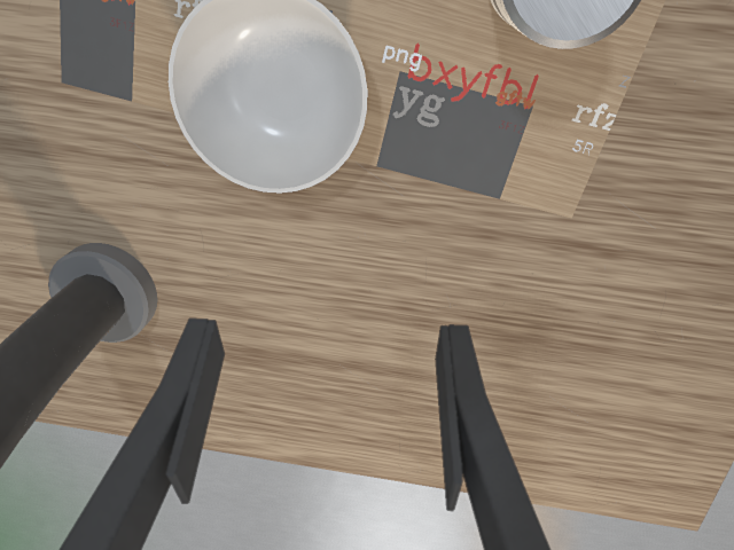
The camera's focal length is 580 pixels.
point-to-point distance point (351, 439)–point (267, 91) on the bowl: 32.8 centimetres
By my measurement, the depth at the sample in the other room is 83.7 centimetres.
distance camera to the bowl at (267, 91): 41.4 centimetres
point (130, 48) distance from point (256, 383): 30 centimetres
